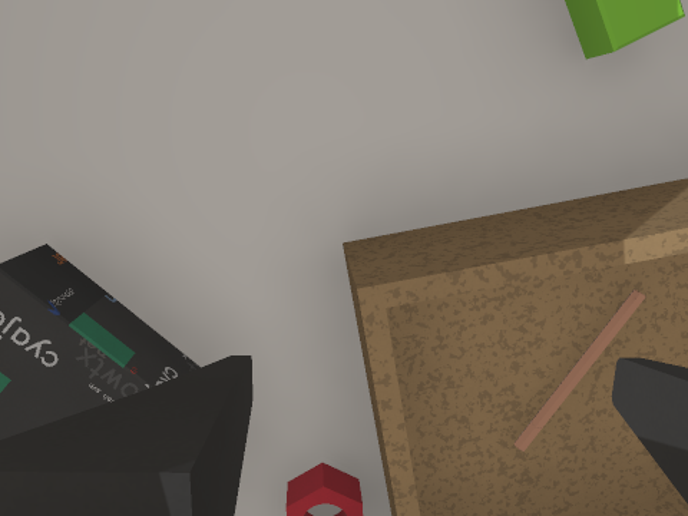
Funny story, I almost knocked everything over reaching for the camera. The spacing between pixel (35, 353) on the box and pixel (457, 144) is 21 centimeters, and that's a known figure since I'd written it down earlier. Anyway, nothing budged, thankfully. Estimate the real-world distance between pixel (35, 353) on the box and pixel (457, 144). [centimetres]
21 cm

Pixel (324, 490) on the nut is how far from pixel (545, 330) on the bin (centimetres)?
Roughly 13.8 cm

